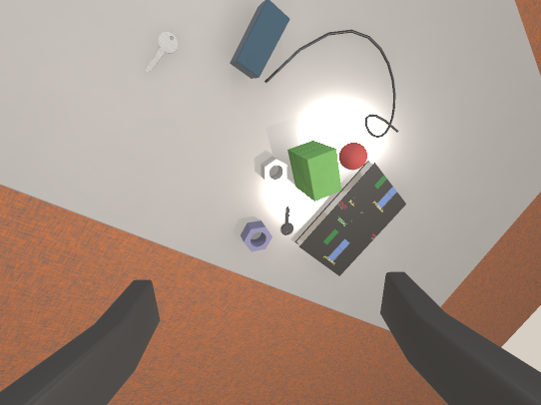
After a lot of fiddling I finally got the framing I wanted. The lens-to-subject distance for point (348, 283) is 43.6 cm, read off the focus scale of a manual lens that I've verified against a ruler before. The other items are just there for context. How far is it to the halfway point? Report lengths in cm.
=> 21.8
